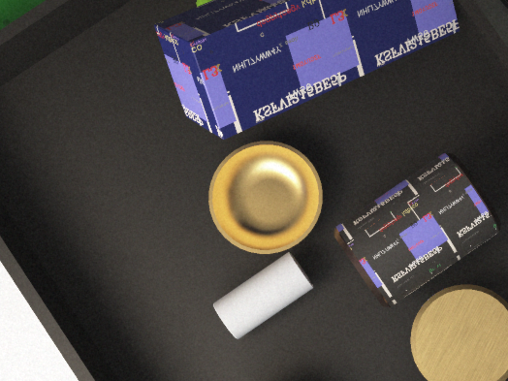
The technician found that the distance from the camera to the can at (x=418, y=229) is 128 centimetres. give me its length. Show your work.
Distance from the camera ≈ 128.0 cm (from the question)
Opposite edges: (358, 270), (479, 187)
Apparent size = √((479 − 358)² + (270 − 187)²) = 147 px
Focal length ≈ 1340 px
Physical size = distance from the camera × apparent size ÷ focal length = 128.0 × 147 ÷ 1340 = 14.0 cm
